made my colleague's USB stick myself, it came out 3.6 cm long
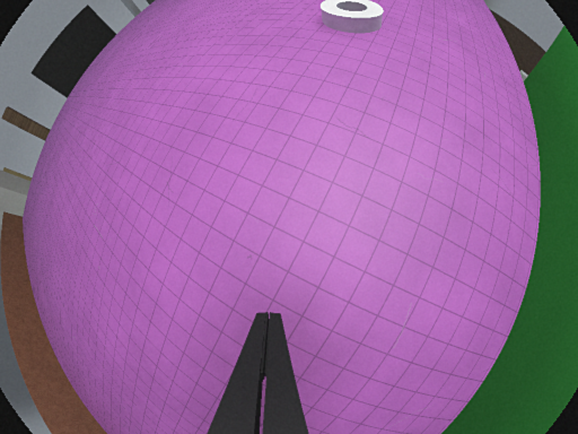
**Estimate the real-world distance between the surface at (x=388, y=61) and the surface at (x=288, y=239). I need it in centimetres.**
around 16.5 cm

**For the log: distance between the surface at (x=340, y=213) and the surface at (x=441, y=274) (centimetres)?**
around 7.2 cm

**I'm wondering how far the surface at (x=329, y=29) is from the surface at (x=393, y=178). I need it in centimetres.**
around 16.7 cm

